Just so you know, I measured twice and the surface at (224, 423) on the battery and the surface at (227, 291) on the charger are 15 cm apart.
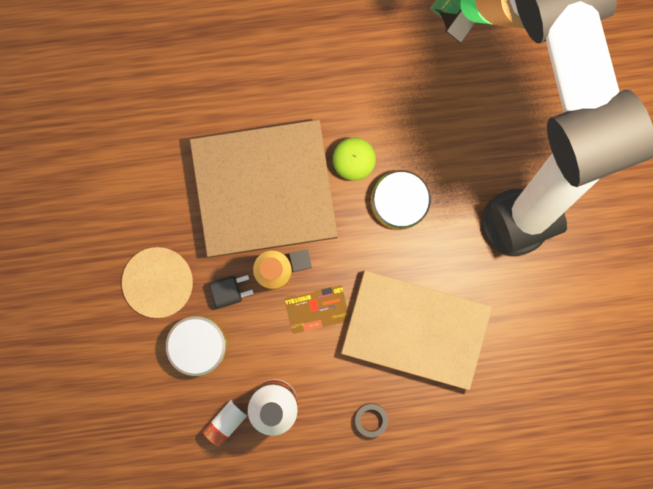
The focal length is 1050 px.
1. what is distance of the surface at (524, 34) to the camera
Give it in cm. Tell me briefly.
The surface at (524, 34) is at a depth of 123.6 cm.
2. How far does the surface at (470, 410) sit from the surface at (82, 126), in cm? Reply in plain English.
Straight-line distance, the surface at (82, 126) to the surface at (470, 410): 55.9 cm.
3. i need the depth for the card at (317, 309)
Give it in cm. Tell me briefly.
The card at (317, 309) sits 121.2 cm from the camera.
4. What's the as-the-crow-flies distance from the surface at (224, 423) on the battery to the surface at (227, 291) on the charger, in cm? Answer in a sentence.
Measured in 3D, the distance from the surface at (224, 423) on the battery to the surface at (227, 291) on the charger is 15 cm.
